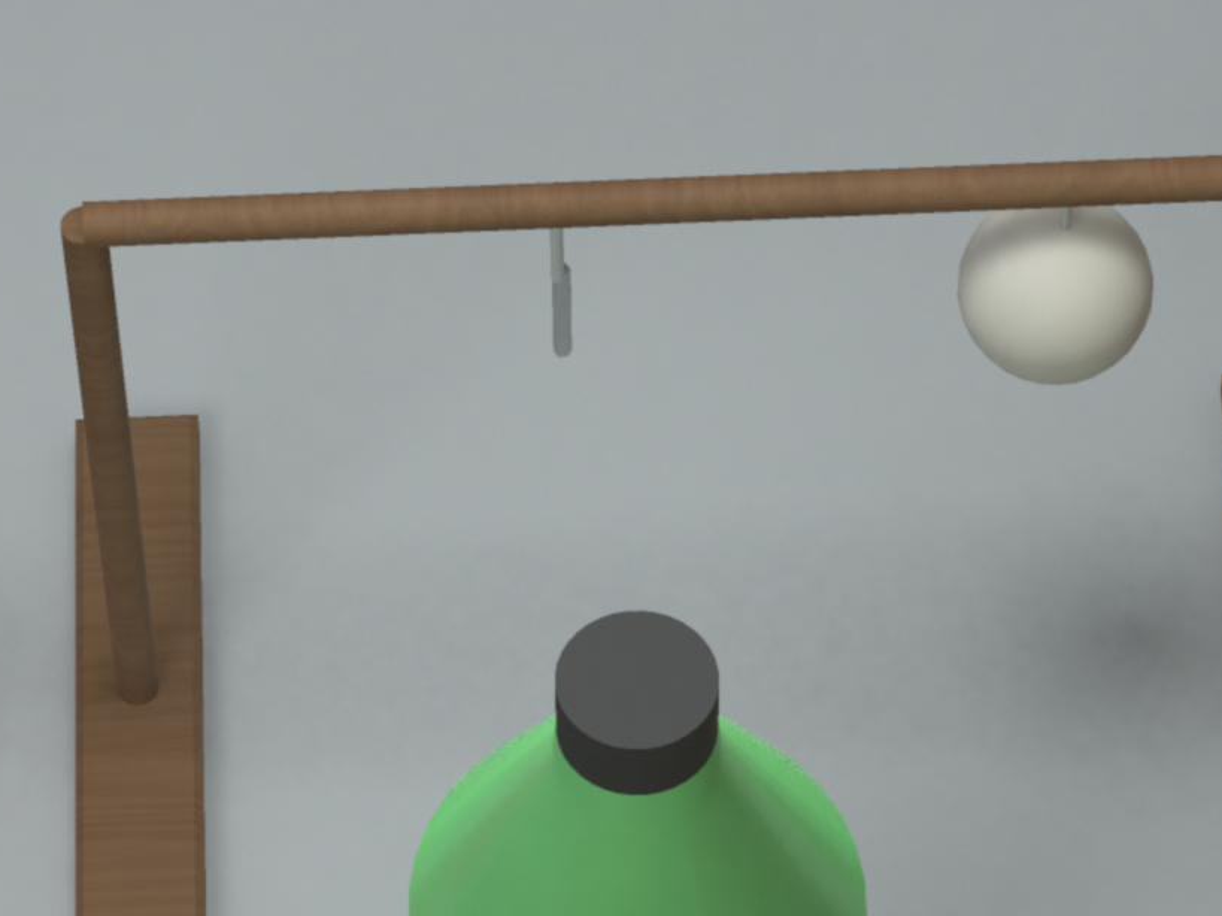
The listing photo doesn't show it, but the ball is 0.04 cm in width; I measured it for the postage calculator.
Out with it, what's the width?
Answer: I think there's been a mix-up: it looks like 0.04 meters, not 0.04 cm.
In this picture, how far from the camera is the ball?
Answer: I'd say 1.39 meters.
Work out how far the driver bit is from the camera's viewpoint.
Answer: Approximately 1.41 meters.
